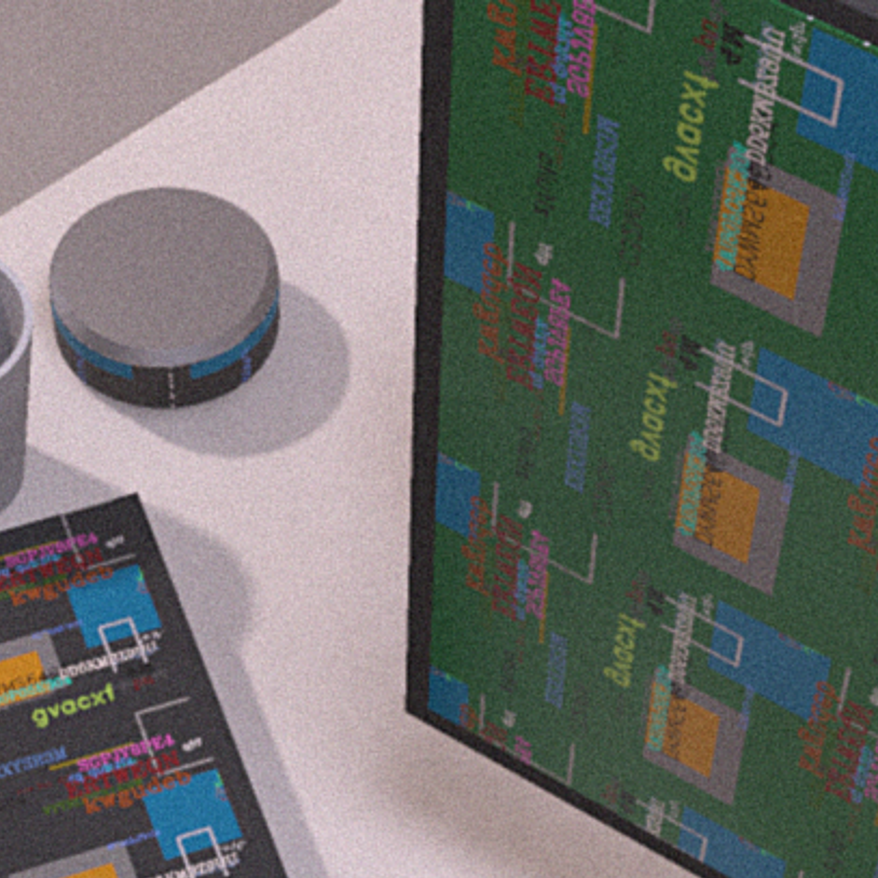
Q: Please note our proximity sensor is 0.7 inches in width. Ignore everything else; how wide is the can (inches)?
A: ~3.3 inches
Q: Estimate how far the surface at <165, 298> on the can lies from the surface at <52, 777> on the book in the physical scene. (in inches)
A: ~8 inches
